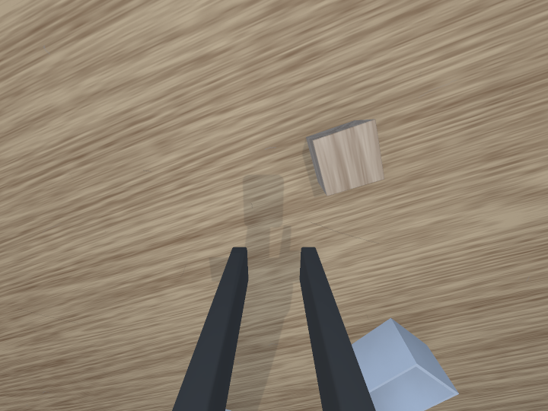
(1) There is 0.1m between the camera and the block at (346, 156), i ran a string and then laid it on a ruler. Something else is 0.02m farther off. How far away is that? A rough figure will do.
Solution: 0.12m.
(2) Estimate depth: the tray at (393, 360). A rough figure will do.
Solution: 0.15m.
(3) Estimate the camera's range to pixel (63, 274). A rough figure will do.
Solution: 0.17m.
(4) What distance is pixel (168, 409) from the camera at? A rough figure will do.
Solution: 0.24m.
